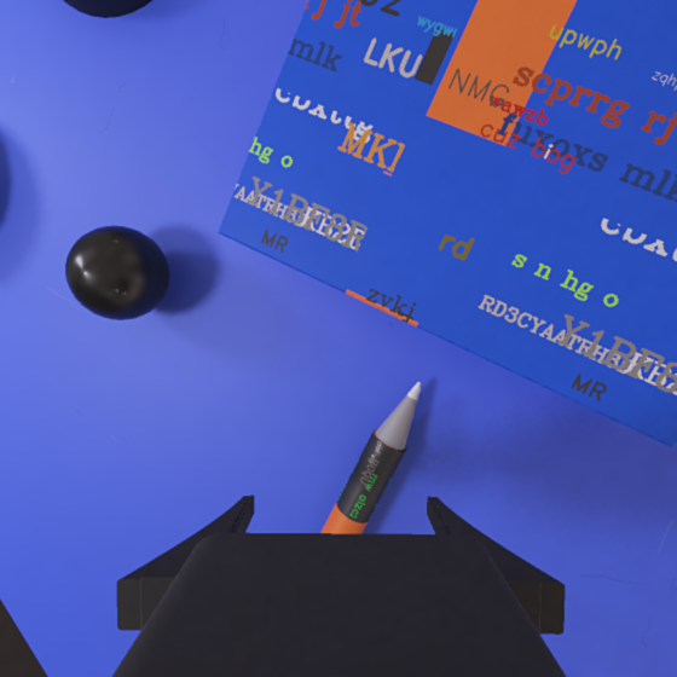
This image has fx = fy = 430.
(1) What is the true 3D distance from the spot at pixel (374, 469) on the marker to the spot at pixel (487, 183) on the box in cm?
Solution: 12.1 cm
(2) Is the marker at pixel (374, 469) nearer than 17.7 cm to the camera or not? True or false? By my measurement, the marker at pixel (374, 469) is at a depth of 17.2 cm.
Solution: True
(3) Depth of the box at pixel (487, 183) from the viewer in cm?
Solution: 13.8 cm
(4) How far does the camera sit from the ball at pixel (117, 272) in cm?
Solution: 16.7 cm
